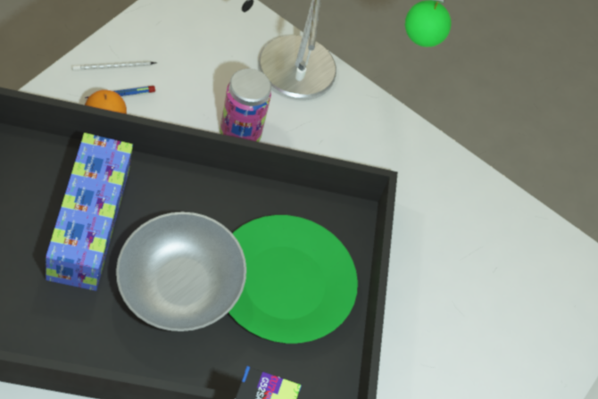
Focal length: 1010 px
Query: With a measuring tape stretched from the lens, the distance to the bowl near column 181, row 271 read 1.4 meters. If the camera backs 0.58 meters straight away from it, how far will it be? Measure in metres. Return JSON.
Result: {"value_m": 1.98}
